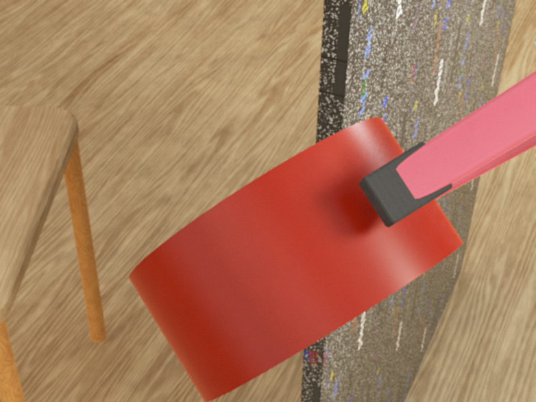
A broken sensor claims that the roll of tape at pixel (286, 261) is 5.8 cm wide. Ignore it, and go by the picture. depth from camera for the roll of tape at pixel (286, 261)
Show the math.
Physical span ≈ 4.8 cm
Endpoints: (247, 184), (337, 328)
Span in pixels = sqrt((337 - 247)^2 + (328 - 184)^2) = 170 px
Focal length ≈ 930 px
Distance from the camera = focal length * physical span / span in pixels = 930 * 4.8 / 170 = 26.3 cm
